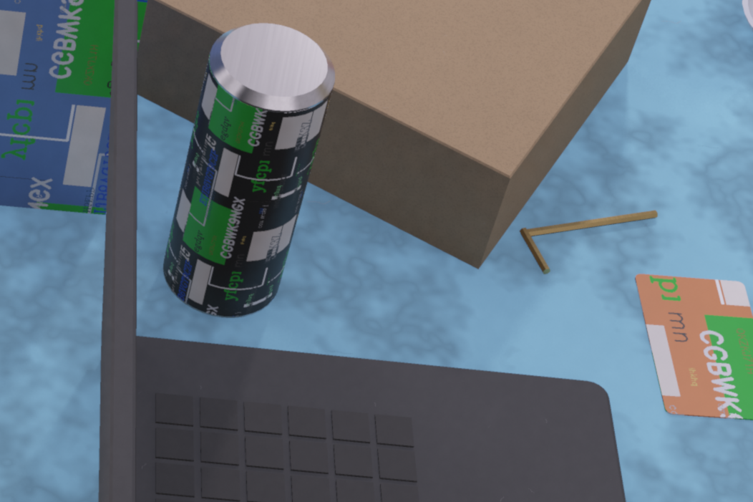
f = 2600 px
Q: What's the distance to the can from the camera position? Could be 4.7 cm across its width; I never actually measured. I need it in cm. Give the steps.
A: Real span ≈ 5.2 cm
Edge pixels: (187, 154), (306, 186)
Apparent span = sqrt((306 - 187)^2 + (186 - 154)^2) = 123 px
Depth = focal length * real span / apparent span = 2600 * 5.2 / 123 = 109.9 cm
